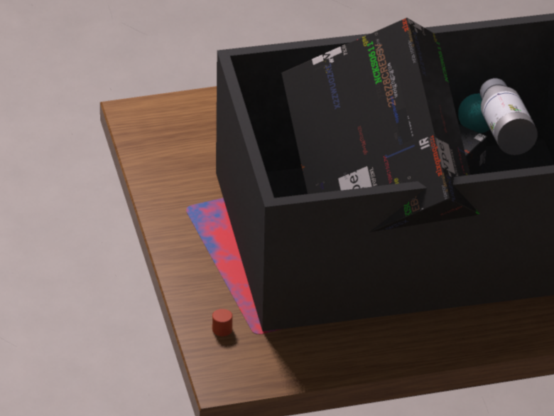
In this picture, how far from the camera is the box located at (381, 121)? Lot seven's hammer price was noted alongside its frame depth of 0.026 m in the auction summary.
around 3.62 m
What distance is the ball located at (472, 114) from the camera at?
around 3.78 m
